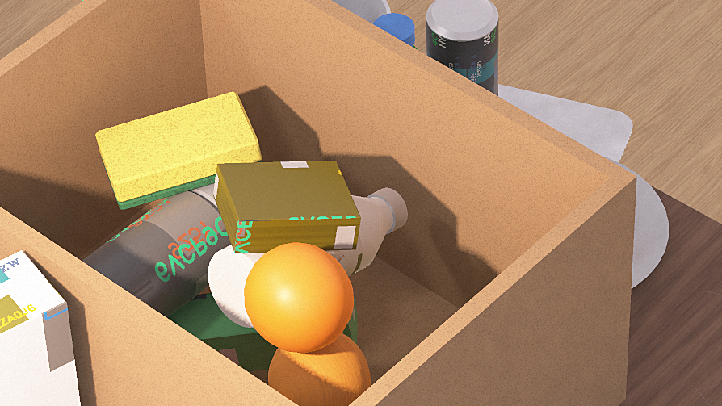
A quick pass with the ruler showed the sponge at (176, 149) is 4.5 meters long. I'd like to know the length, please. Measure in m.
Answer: It looks closer to 0.11 meters, so I'd double-check that 4.5 meters.
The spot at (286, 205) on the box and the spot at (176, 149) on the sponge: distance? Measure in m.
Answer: About 0.12 meters.
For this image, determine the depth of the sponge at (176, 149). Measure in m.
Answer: 2.13 meters.
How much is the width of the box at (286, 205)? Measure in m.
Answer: Approximately 0.09 meters.
